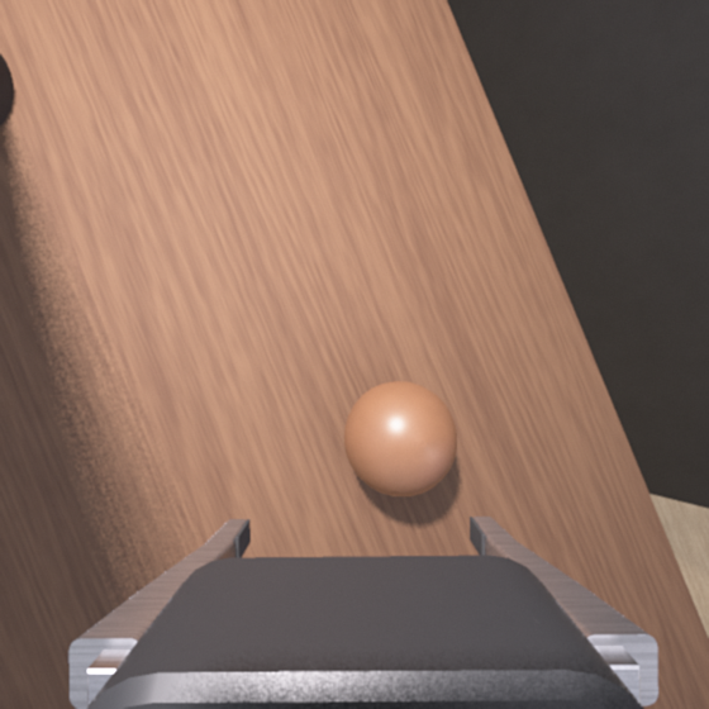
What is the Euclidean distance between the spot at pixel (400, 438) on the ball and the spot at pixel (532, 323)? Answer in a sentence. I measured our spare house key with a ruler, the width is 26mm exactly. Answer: I'd say 172mm.
